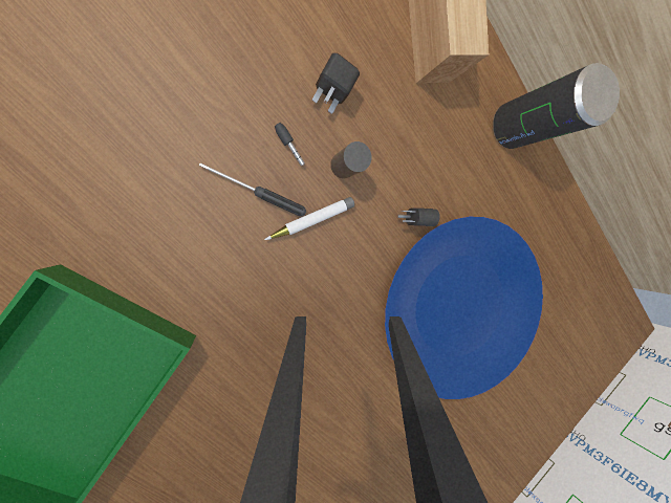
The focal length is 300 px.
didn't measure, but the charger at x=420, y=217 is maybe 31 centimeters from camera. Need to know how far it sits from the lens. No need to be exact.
Around 38 centimeters
